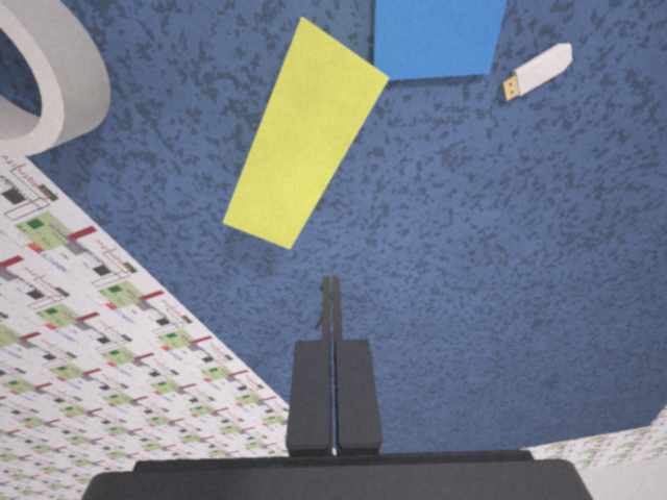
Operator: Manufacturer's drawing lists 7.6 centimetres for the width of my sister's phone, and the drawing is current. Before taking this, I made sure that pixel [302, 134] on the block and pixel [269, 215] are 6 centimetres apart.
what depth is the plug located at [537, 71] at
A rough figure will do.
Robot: 20 centimetres
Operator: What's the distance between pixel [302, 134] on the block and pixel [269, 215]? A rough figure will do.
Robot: 6 centimetres
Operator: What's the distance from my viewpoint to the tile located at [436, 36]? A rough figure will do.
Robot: 18 centimetres
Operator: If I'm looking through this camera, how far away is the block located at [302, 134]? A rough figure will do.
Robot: 17 centimetres
